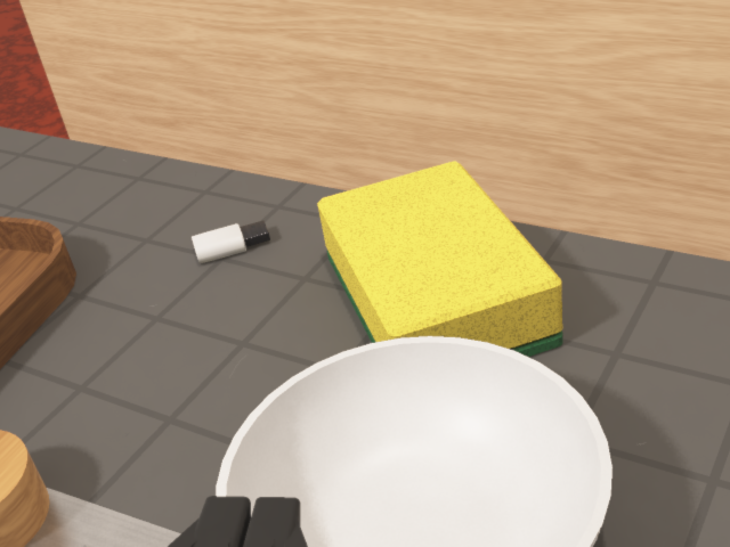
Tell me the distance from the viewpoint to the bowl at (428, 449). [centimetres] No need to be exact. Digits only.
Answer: 32
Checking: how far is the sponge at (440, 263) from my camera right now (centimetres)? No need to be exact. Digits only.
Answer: 36
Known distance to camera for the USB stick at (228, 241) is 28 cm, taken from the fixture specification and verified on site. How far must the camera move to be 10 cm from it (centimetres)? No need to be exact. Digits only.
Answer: 18
